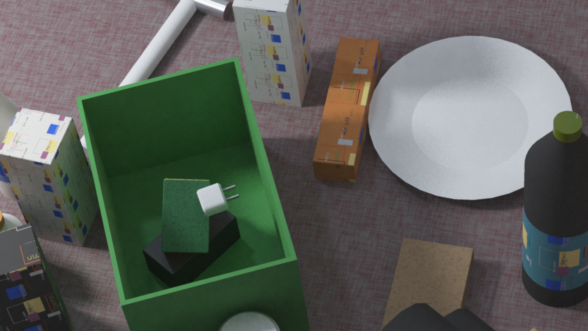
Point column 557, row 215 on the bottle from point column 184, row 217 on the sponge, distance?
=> 0.45 metres
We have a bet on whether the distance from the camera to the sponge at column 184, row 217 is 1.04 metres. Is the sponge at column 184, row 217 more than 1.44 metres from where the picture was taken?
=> yes
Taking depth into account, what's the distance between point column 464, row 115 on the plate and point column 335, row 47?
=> 0.21 metres
